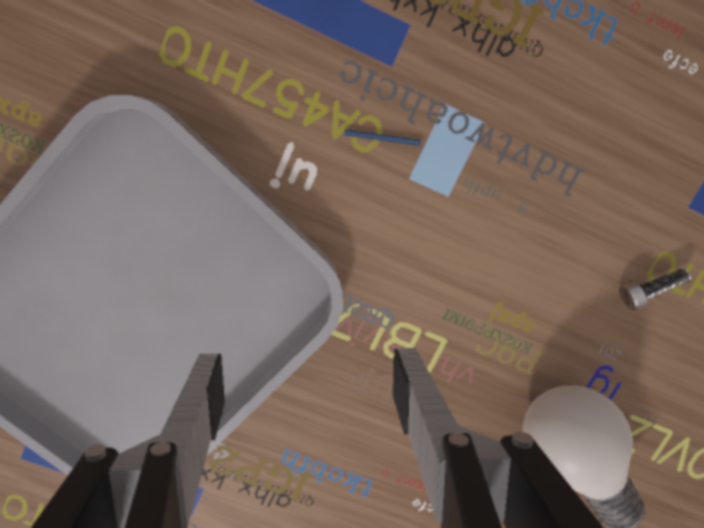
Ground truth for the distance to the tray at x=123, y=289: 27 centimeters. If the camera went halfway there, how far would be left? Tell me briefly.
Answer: It works out to 13.5 centimeters.
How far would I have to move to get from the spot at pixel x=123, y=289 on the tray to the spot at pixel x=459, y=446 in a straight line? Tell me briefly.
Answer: 20.3 centimeters
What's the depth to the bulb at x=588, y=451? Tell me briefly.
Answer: That's 26.7 centimeters.
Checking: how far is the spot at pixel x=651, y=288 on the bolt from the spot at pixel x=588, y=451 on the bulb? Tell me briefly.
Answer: It comes to 9 centimeters.
